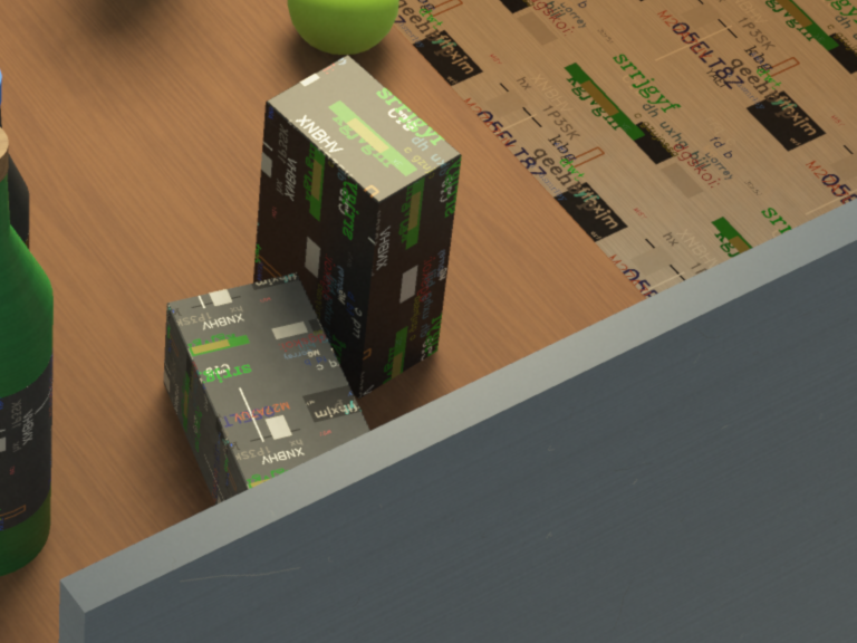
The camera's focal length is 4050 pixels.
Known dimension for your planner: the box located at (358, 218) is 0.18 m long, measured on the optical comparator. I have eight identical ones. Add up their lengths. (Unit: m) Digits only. 1.44
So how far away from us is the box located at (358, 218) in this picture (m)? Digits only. 2.19
